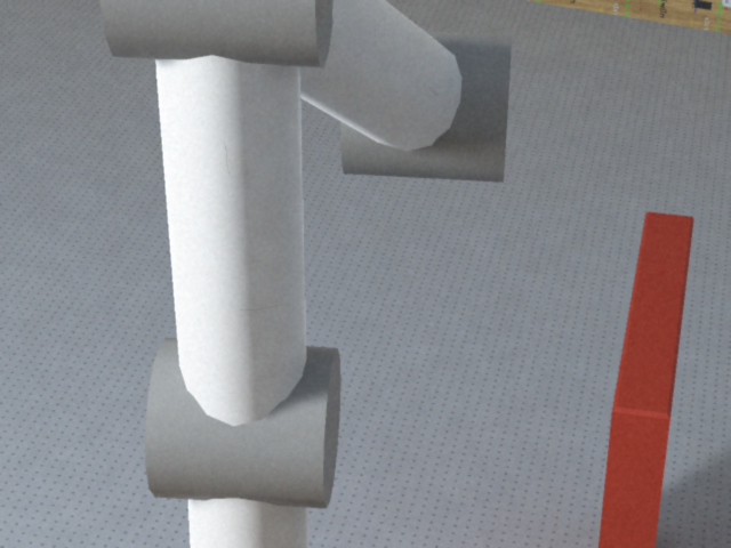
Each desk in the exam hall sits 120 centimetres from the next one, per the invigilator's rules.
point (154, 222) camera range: 313.2 centimetres
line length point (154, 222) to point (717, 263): 99.9 centimetres
